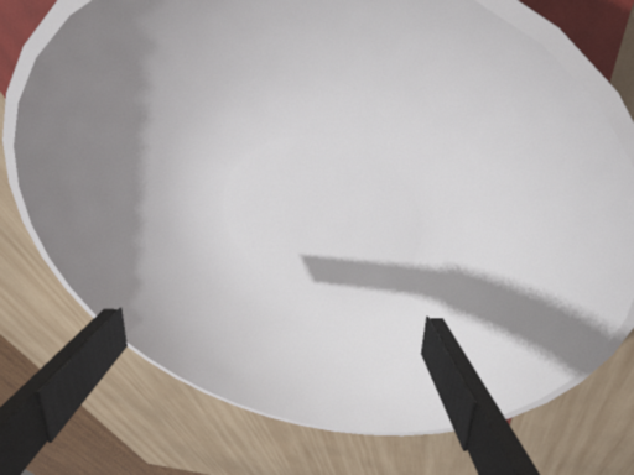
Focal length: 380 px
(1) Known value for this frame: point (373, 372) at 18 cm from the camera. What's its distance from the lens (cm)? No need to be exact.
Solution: 18 cm.
